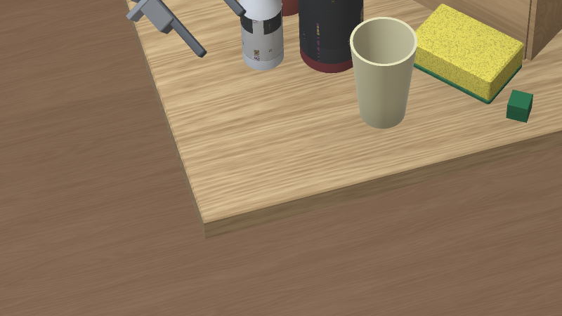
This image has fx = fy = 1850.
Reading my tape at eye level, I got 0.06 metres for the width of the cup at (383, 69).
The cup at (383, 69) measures 0.06 metres across.
